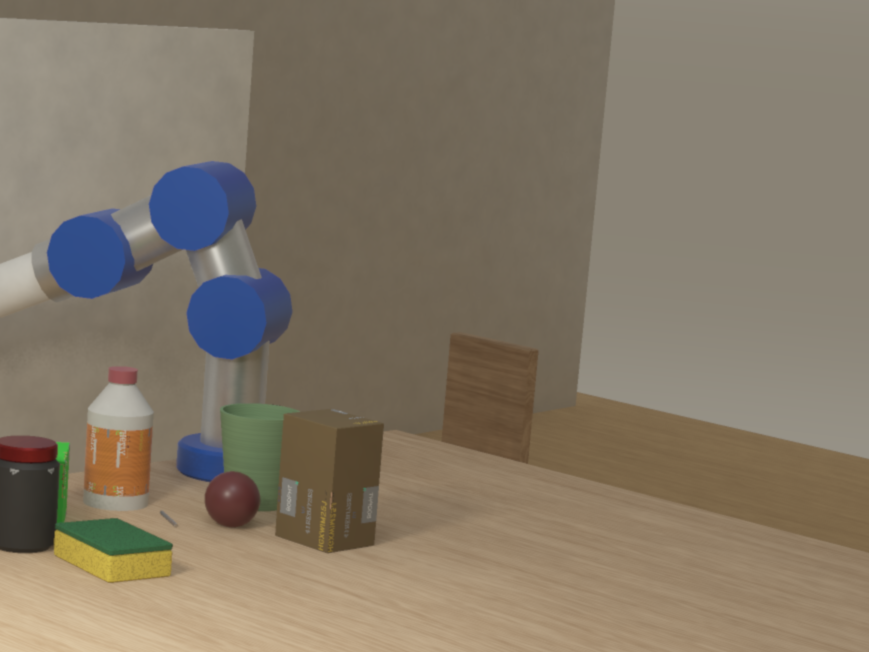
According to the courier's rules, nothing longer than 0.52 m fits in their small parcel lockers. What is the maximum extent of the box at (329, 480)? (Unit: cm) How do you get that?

Distance from the camera ≈ 227.5 cm
Endpoints: (324, 552), (334, 410)
Size in pixels = √((334 - 324)² + (552 - 410)²) = 142 px
Focal length ≈ 2310 px
True size = distance from the camera × size in pixels / focal length = 227.5 × 142 / 2310 = 14.0 cm
